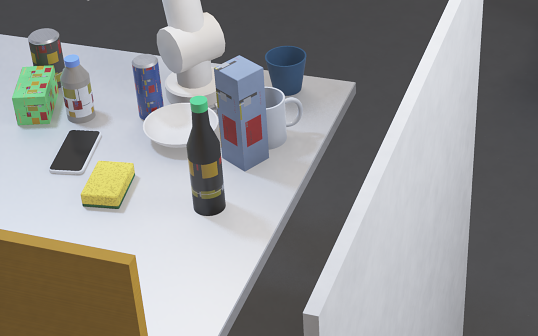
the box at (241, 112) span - 22 centimetres
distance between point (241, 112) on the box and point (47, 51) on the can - 53 centimetres
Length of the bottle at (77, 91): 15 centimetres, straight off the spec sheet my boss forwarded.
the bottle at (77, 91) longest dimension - 15 centimetres
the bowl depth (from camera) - 242 centimetres
